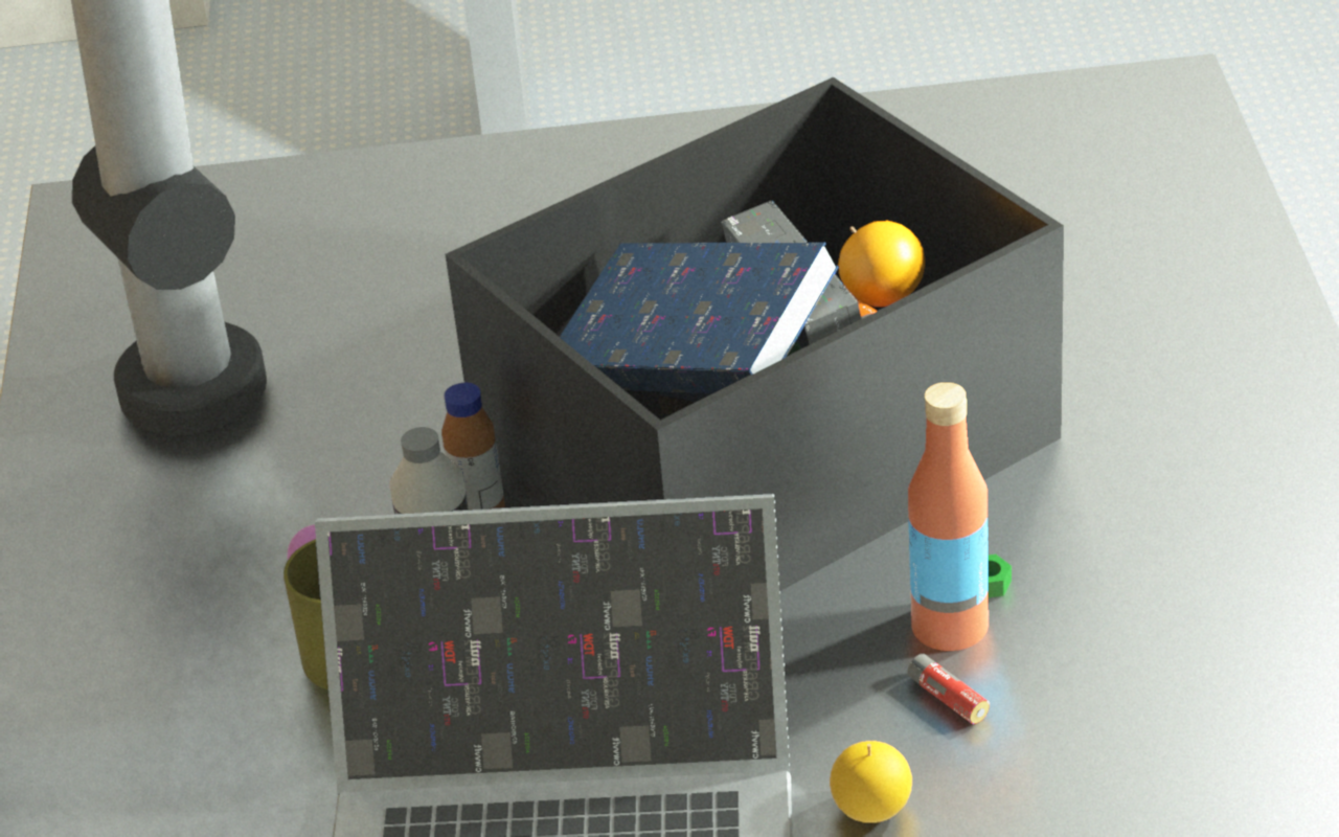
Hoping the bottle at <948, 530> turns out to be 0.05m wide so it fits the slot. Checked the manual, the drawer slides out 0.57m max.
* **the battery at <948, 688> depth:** 2.22m
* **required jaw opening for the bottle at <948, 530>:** 0.06m
